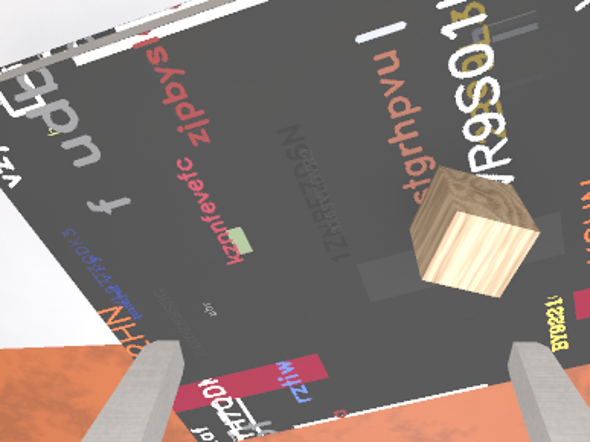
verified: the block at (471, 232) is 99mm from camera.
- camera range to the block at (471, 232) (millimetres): 99
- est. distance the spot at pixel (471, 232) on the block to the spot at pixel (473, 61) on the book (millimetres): 34
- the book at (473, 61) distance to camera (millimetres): 97
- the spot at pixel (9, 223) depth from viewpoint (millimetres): 157
